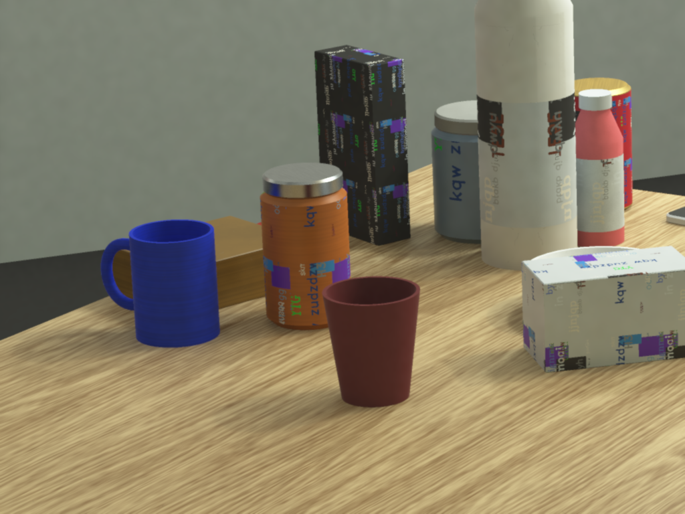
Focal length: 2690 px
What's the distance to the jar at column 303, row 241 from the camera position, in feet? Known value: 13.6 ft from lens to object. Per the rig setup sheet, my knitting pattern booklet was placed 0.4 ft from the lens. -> 13.6
